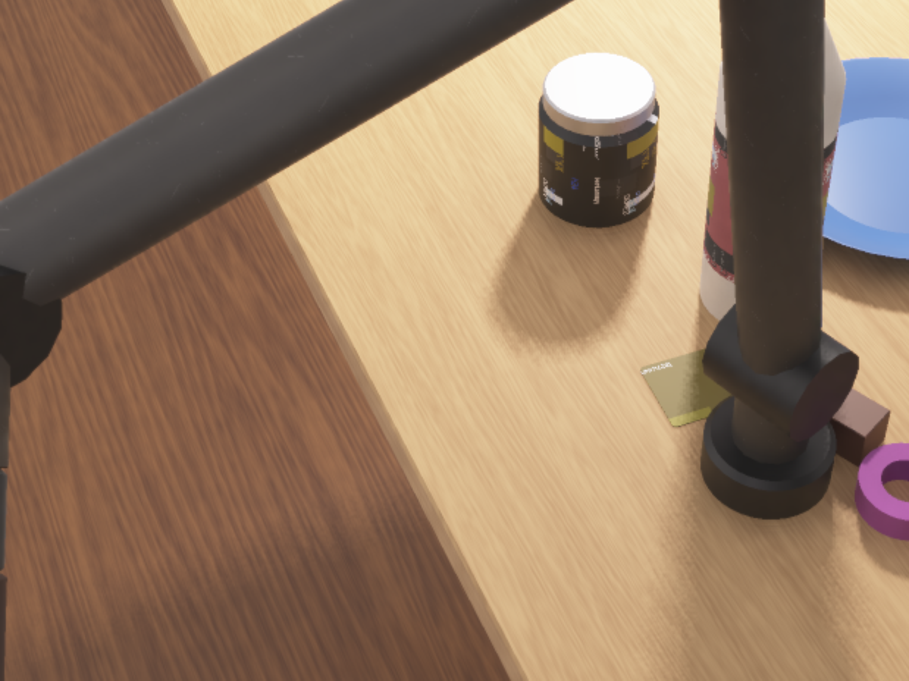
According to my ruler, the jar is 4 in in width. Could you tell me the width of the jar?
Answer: 4 in
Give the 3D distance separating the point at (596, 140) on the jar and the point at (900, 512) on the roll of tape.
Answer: 16 in
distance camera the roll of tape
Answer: 47 in
